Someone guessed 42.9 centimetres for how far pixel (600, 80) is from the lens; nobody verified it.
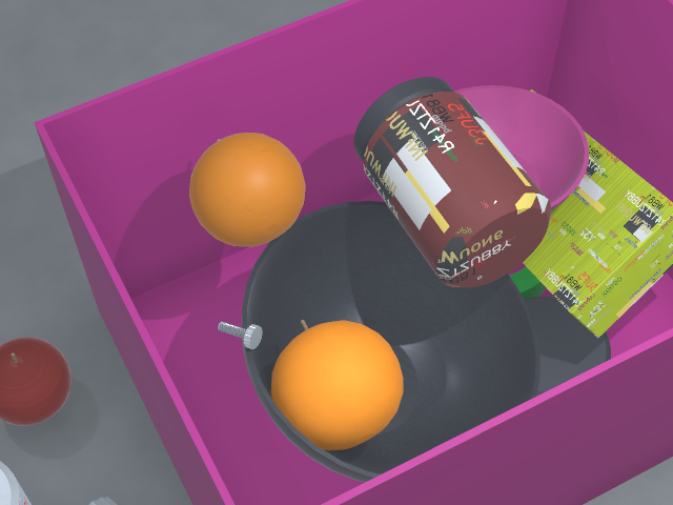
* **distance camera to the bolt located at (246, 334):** 69.6 centimetres.
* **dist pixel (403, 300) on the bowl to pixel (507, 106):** 15.7 centimetres.
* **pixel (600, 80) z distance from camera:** 87.9 centimetres.
